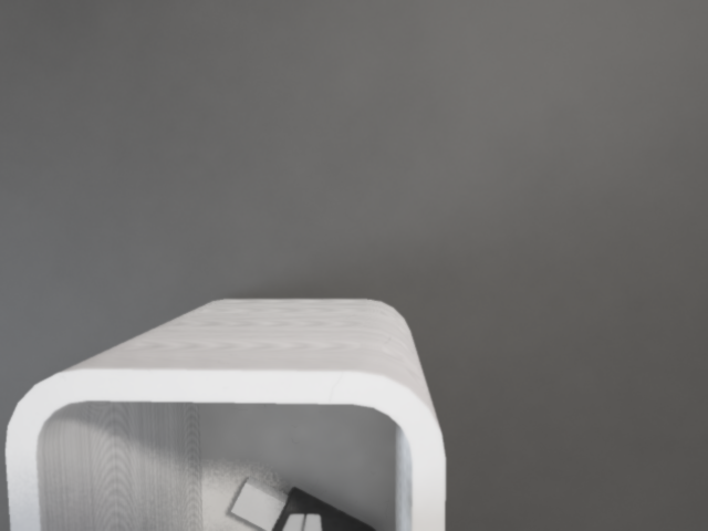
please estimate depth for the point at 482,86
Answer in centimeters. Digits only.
17.2

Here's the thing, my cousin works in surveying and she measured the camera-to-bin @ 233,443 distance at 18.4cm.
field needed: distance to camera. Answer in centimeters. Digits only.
18.4

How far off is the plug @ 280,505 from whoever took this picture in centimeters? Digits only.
17.3

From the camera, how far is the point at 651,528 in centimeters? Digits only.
18.2

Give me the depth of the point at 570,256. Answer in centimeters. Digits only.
17.5

